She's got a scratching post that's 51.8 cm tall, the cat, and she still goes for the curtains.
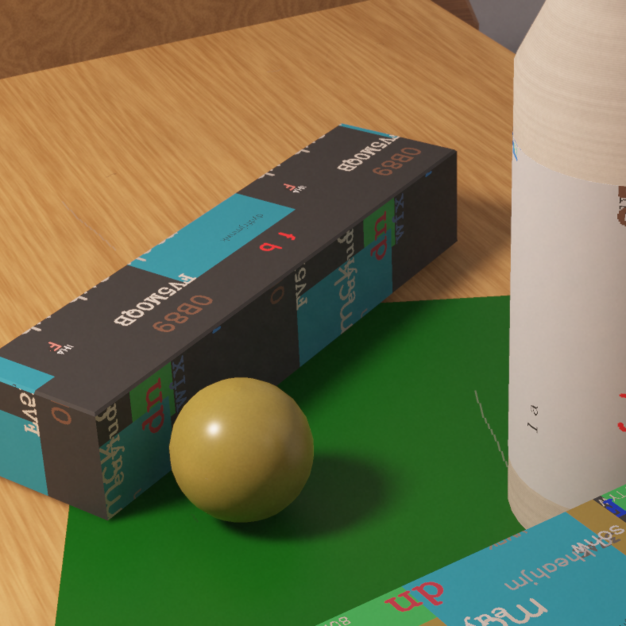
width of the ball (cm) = 3.9
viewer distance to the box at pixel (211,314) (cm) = 53.2
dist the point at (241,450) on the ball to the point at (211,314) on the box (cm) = 6.5
